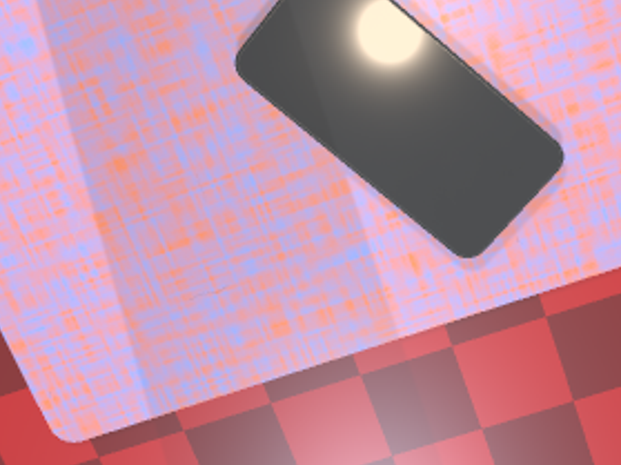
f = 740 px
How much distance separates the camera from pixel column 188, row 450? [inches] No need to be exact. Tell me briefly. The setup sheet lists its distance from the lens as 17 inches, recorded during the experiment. According to the information above, 17 inches.
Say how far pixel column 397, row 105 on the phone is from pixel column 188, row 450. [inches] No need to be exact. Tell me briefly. Straight line: 9 inches.
